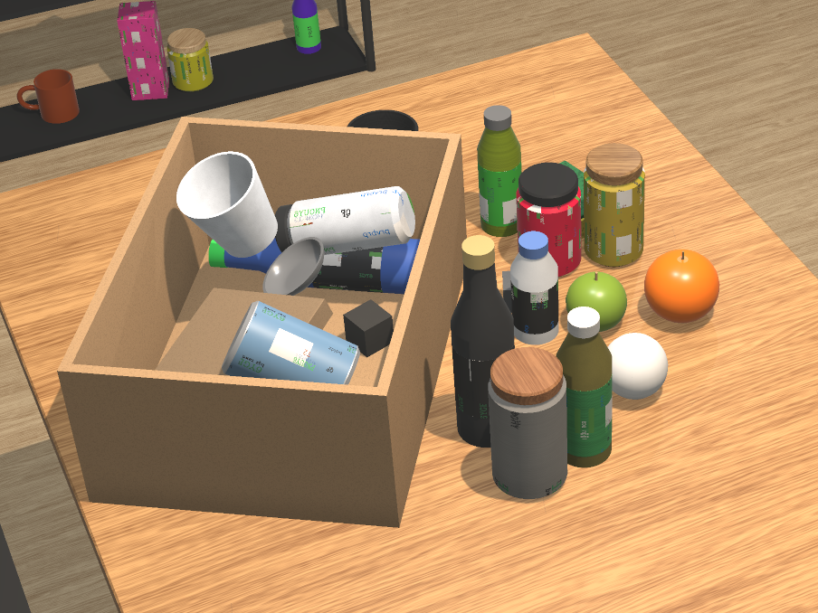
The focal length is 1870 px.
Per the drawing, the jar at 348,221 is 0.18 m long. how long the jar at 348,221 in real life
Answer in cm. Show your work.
True size = 18.0 cm, as given
So the length is 18.0 cm.
